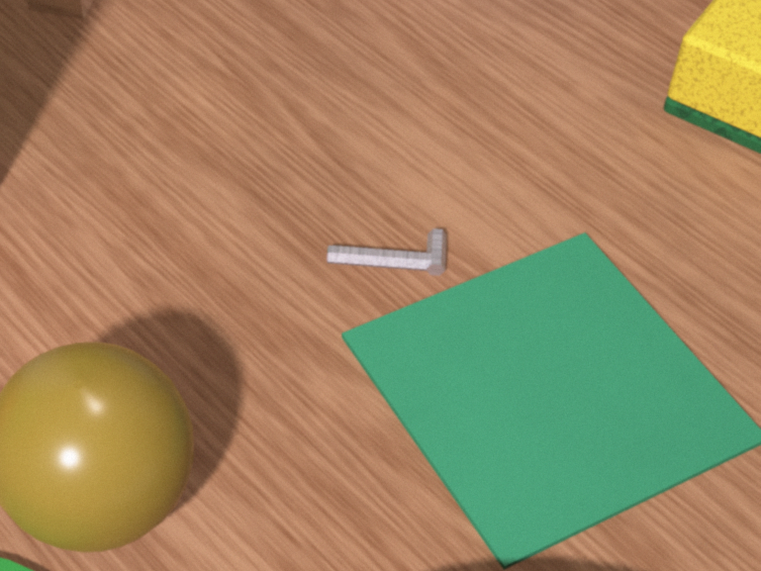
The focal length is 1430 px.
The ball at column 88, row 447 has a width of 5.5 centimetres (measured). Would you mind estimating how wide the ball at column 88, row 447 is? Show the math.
Physical size = 5.5 cm (your figure)
No estimate is needed, so the answer is 5.5 cm.
